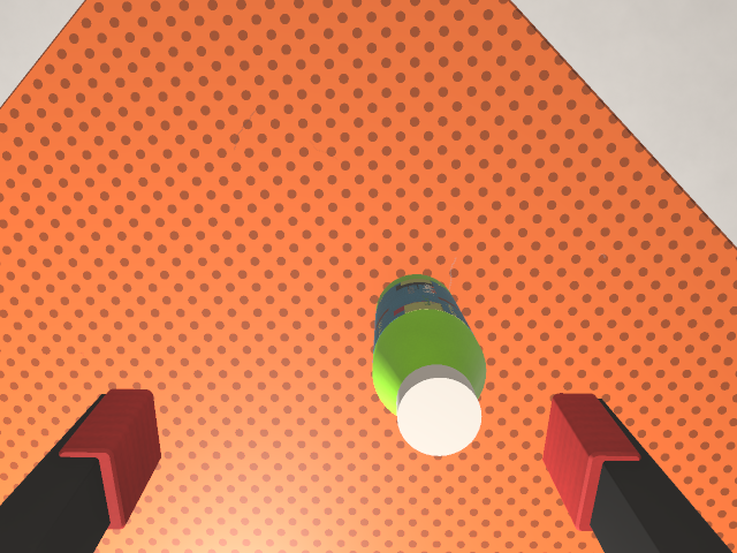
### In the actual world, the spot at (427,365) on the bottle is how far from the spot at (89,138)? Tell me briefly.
Straight line: 25 cm.

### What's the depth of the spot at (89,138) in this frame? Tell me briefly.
The spot at (89,138) sits about 31 cm away.

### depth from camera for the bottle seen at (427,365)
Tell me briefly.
Depth: 20 cm.

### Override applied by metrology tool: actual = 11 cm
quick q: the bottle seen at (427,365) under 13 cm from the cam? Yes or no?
yes

